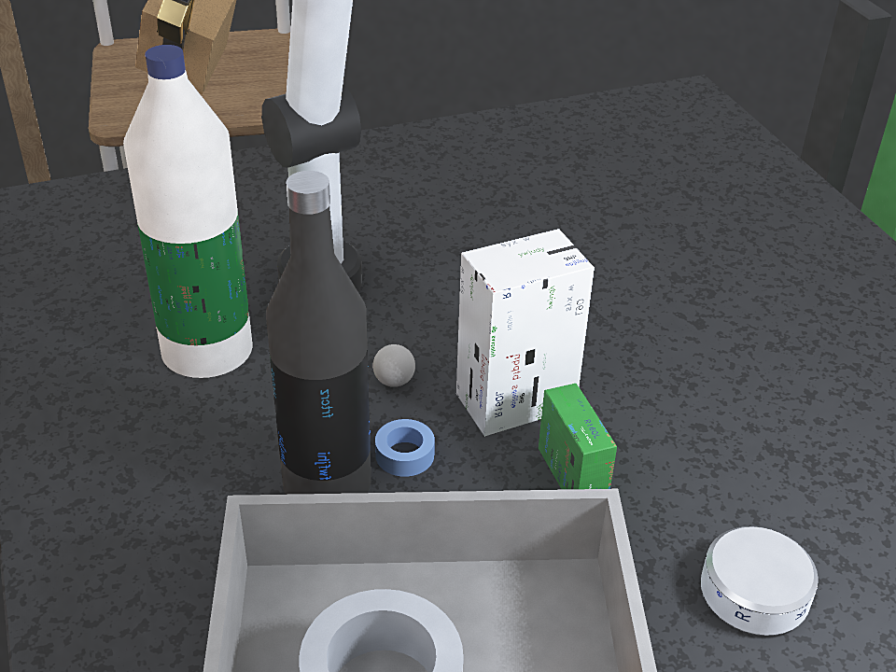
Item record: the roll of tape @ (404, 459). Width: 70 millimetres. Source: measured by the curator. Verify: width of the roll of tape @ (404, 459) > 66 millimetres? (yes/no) yes
